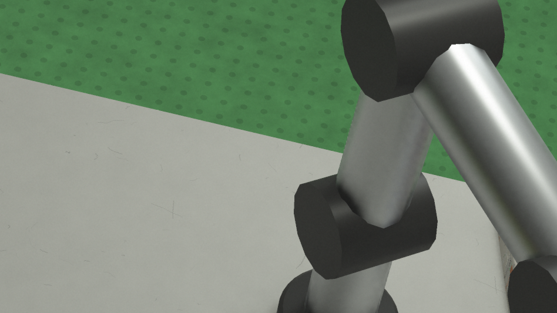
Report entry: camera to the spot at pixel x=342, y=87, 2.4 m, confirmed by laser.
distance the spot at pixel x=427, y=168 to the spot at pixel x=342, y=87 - 0.2 m
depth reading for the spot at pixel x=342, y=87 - 2.4 m
